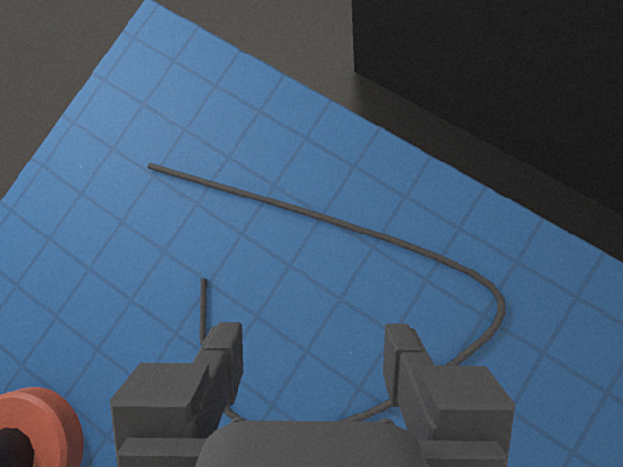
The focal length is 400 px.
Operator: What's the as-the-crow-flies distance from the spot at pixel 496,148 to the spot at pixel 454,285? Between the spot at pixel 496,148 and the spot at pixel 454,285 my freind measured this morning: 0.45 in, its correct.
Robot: That 0.45 in doesn't fit this picture. I'd estimate 30.2 in.
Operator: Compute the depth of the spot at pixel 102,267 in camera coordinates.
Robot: 12.9 in
